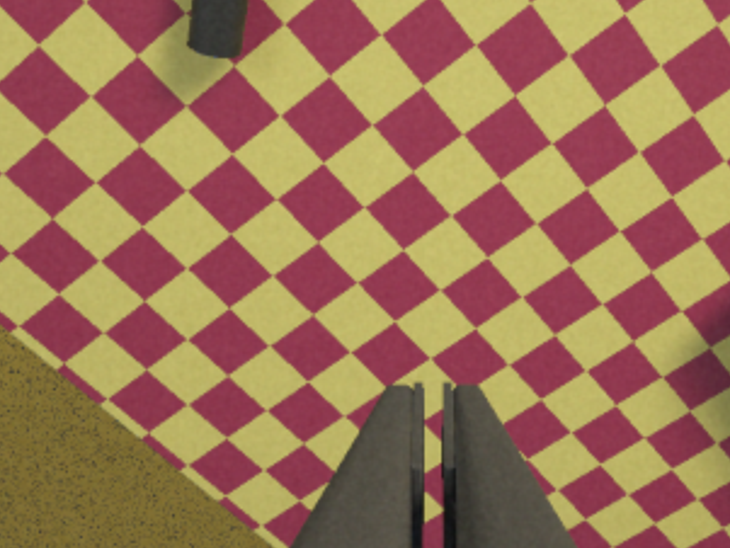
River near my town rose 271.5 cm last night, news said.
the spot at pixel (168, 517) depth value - 120.6 cm
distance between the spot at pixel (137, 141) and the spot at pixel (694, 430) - 15.5 cm
